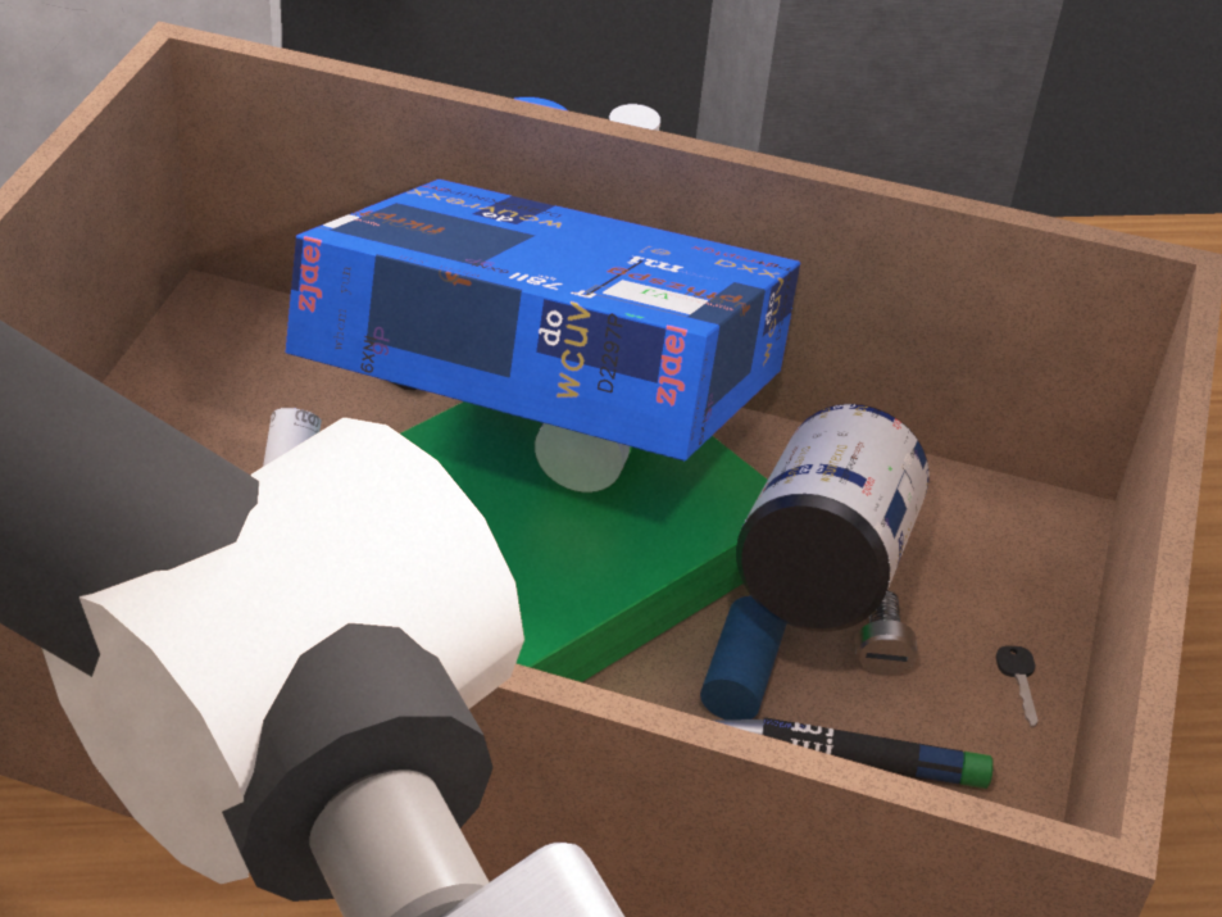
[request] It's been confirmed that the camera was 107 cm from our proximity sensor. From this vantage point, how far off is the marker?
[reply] about 93.4 cm
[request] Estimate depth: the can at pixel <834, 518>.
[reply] about 90.1 cm
